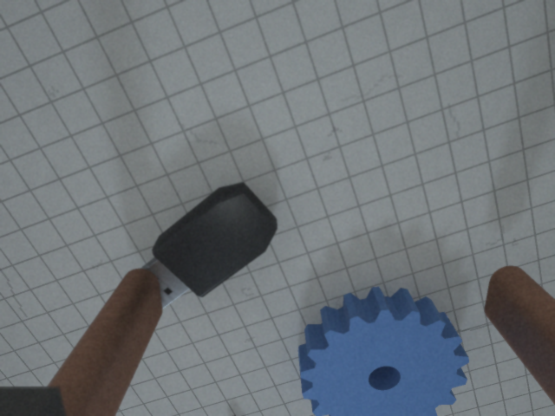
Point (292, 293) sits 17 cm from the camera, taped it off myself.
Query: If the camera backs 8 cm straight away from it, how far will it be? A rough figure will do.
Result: 25 cm.
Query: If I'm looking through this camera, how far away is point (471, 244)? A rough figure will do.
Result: ~16 cm.
